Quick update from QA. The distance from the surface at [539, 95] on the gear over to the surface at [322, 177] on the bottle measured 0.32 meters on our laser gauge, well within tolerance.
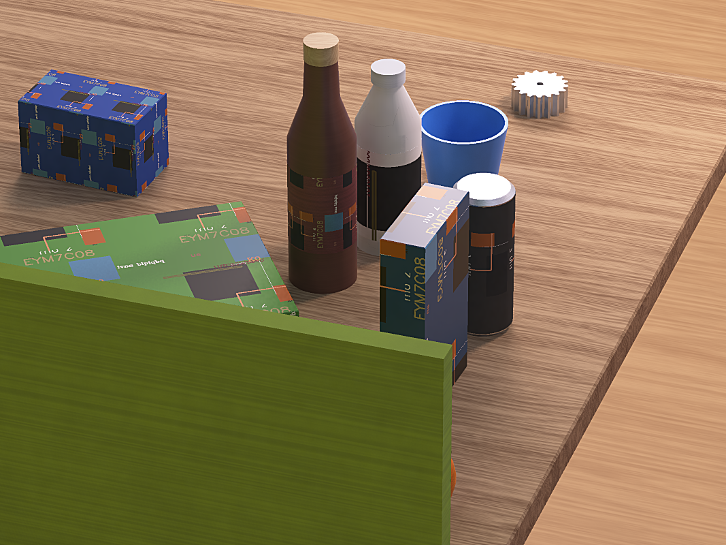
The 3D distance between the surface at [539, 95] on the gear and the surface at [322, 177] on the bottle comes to 0.32 meters.
